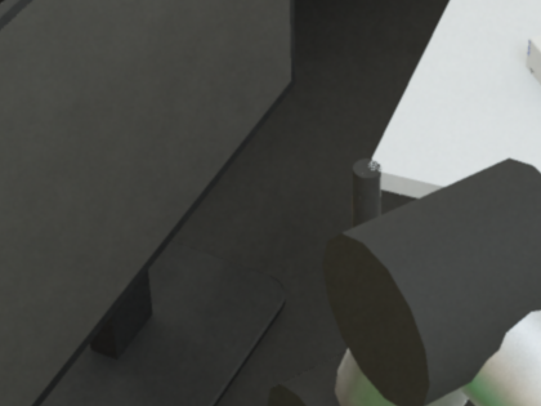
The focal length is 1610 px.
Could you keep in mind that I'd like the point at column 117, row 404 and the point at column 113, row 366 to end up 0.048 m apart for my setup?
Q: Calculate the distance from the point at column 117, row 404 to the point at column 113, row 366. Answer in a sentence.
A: That's roughly 0.039 m.
